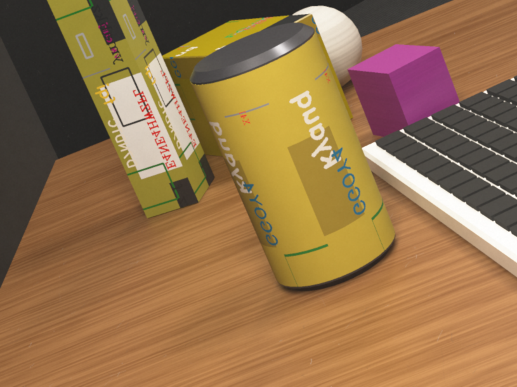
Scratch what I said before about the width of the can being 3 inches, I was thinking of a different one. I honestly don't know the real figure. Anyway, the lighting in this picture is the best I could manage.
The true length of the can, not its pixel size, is 5.2 inches.
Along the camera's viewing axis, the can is 24.2 inches out.
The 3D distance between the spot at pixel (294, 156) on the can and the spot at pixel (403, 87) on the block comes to 7.6 inches.
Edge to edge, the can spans 2.5 inches.
